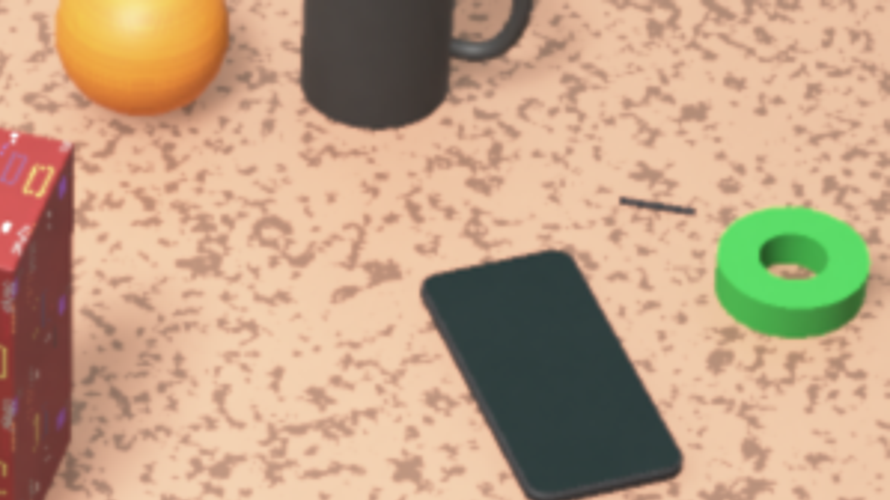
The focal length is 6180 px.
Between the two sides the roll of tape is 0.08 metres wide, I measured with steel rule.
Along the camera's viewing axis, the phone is 3.22 metres out.
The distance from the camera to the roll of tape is 3.25 metres.
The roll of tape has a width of 0.08 metres.
